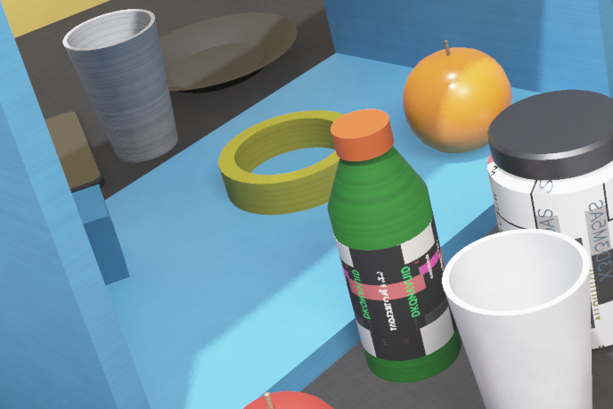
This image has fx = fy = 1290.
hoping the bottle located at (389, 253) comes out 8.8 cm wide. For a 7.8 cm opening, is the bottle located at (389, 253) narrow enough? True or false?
True.
